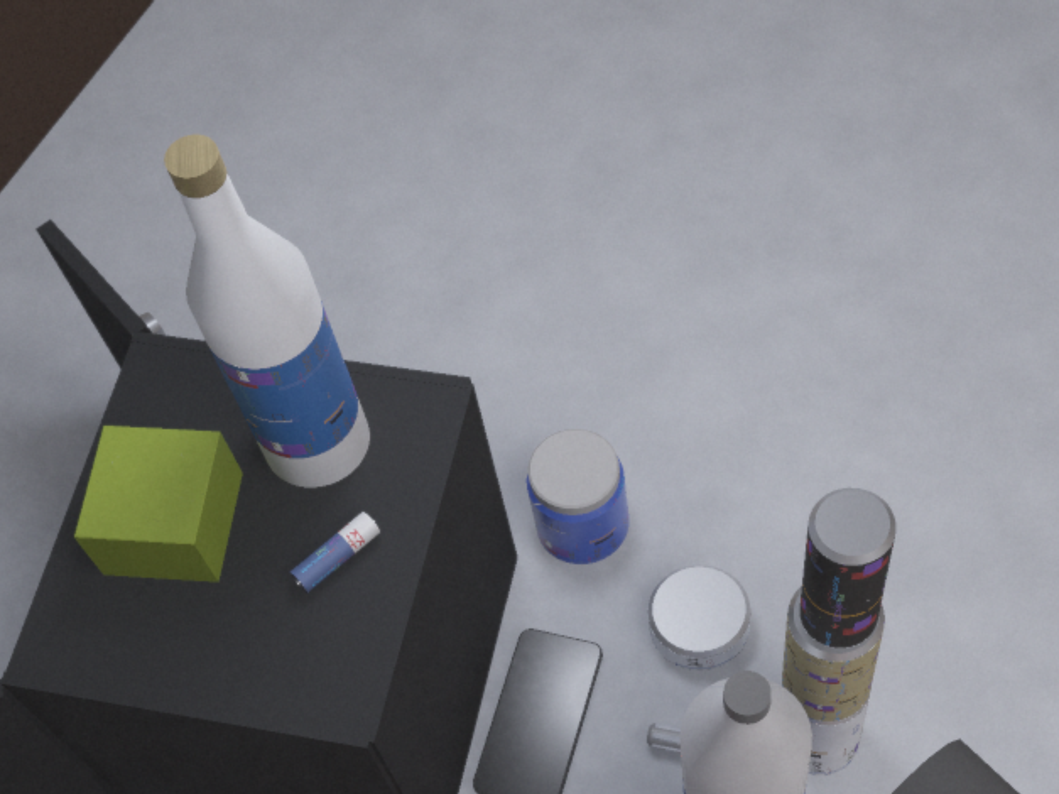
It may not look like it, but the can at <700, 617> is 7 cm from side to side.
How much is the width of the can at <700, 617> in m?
0.07
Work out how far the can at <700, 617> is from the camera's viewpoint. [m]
1.143
